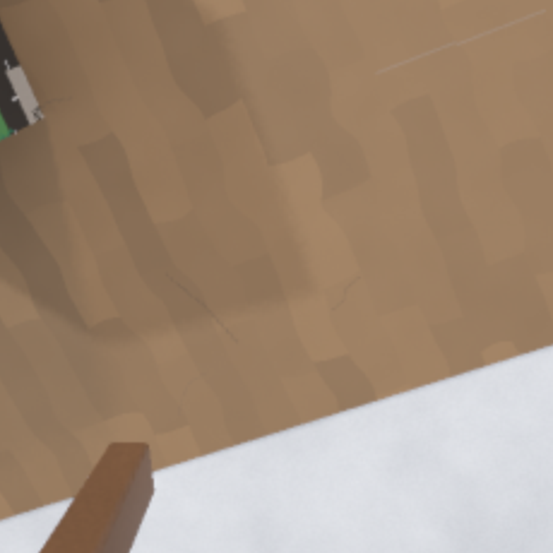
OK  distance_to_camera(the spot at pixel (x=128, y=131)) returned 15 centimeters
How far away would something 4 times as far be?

60 centimeters

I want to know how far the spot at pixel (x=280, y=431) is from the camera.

about 18 centimeters

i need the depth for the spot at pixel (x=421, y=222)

about 15 centimeters

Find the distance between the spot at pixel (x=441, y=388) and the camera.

about 17 centimeters

